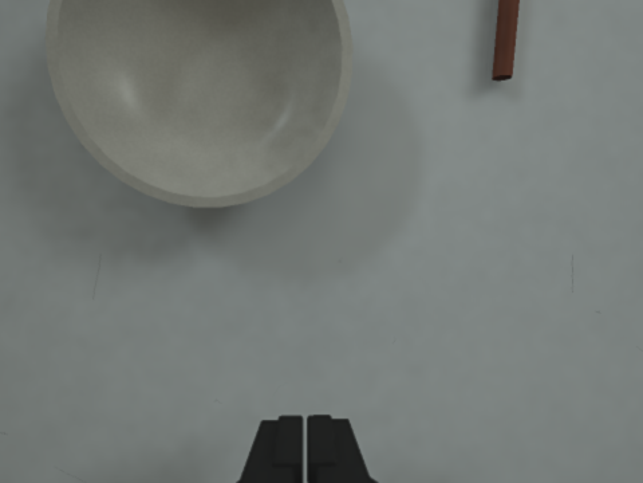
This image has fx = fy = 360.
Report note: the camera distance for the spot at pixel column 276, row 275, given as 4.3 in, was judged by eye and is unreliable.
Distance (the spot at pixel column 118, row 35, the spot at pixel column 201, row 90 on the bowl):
1.1 in
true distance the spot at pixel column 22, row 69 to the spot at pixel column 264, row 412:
5.7 in
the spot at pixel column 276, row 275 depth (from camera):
5.1 in
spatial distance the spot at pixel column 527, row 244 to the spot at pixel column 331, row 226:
2.9 in
